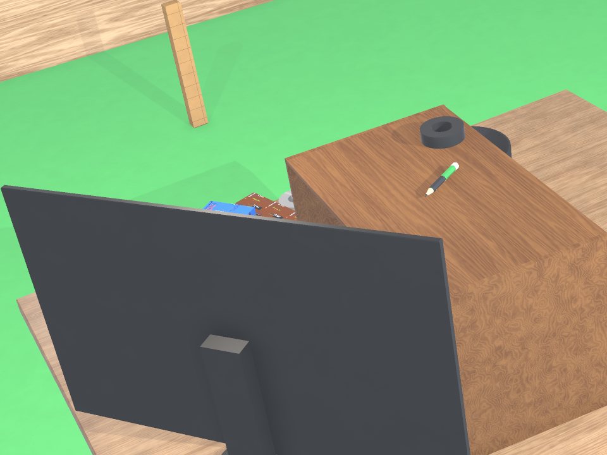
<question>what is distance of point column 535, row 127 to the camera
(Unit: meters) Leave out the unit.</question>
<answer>2.43</answer>
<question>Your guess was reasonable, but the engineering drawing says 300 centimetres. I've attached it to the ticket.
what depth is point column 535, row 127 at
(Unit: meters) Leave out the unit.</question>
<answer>3</answer>
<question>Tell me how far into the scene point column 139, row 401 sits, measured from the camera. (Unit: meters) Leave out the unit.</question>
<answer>2.08</answer>
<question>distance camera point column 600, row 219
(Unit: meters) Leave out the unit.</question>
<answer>2.62</answer>
